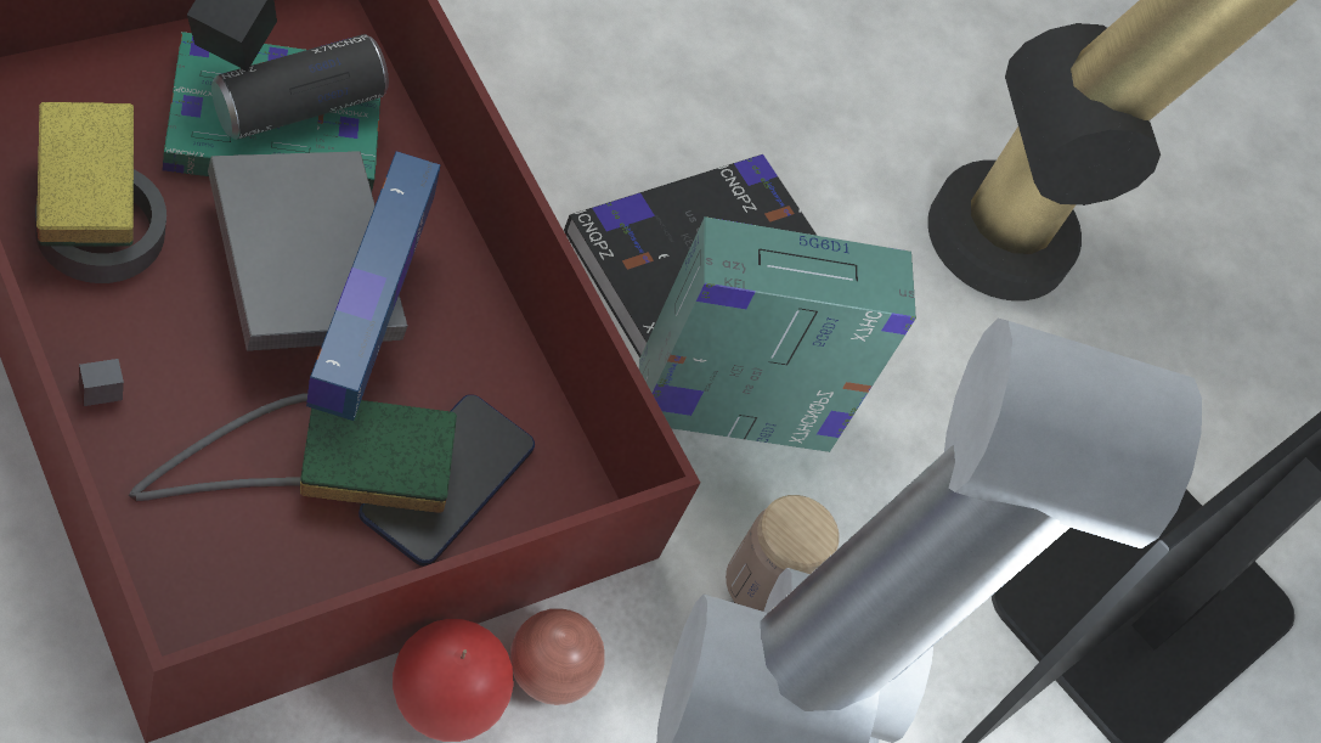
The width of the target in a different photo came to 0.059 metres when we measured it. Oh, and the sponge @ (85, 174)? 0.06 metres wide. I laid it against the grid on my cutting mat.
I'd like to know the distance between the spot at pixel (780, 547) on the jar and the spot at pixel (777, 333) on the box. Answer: A straight line from the spot at pixel (780, 547) on the jar to the spot at pixel (777, 333) on the box would be 0.13 metres long.
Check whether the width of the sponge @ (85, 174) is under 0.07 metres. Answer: Yep
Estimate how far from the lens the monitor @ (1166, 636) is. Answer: Relative to the camera, the monitor @ (1166, 636) sits at a depth of 1.33 metres.
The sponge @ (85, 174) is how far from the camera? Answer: The scene depth at the sponge @ (85, 174) is 1.31 metres.
